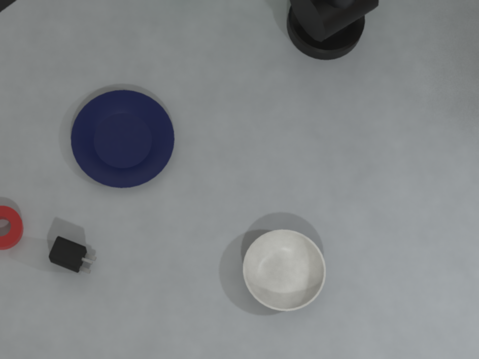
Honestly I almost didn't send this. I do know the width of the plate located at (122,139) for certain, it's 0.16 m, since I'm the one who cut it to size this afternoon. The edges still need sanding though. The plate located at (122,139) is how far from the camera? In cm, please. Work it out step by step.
Real size = 16.0 cm (from the question)
Endpoints: (71, 138), (174, 138)
Size in pixels = 174 − 71 = 103 px
Focal length ≈ 1090 px
Depth = focal length × real size / size in pixels = 1090 × 16.0 / 103 = 169.3 cm
